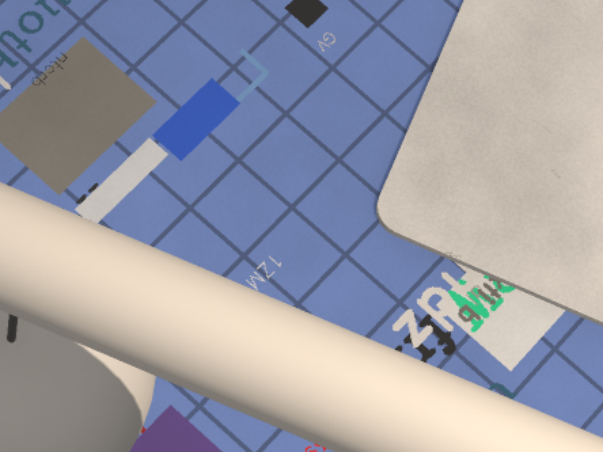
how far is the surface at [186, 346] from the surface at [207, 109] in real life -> about 35.5 cm
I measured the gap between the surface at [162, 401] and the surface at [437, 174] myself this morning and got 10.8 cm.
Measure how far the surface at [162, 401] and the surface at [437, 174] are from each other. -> 10.8 cm
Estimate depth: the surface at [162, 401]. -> about 69.8 cm
